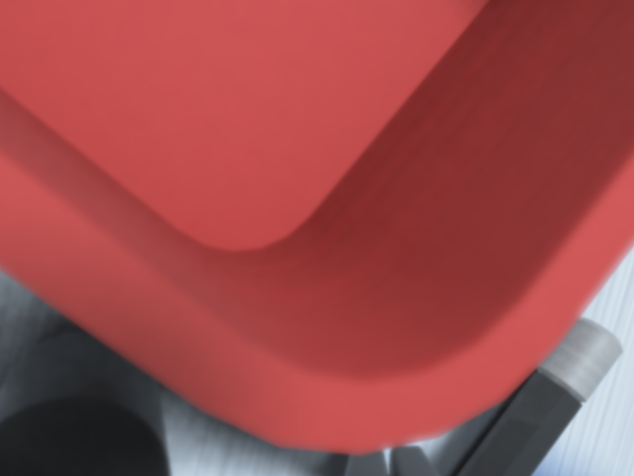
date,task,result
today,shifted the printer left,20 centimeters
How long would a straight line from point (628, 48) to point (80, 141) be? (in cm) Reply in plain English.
7.1 centimeters or so.
